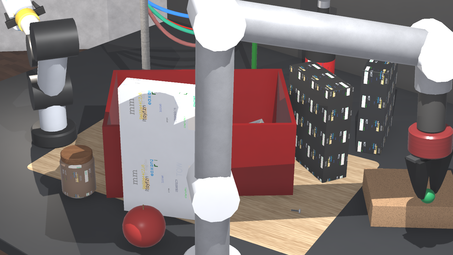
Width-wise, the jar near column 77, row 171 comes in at 0.07 m.
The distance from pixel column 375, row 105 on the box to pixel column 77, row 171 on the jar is 0.69 m.
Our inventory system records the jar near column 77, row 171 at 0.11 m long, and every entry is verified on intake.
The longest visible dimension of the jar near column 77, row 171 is 0.11 m.
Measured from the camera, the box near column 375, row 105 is 1.87 m away.
